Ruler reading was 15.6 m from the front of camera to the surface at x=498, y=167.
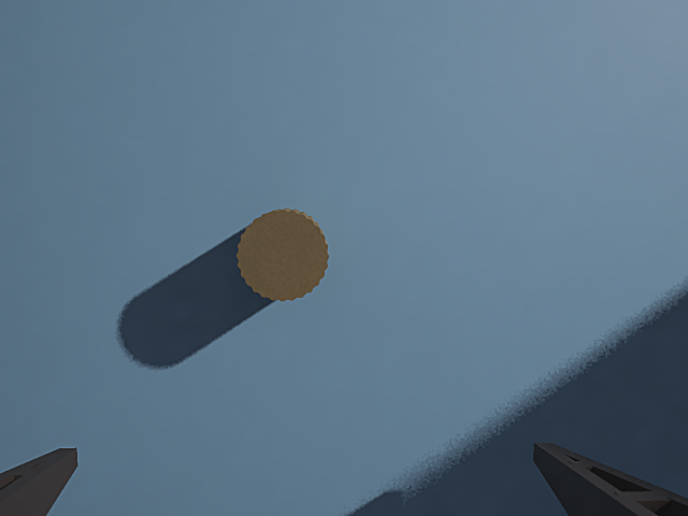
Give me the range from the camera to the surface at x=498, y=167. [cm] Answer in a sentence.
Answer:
Roughly 15.6cm. The 15.6 m figure must have the wrong number or unit.
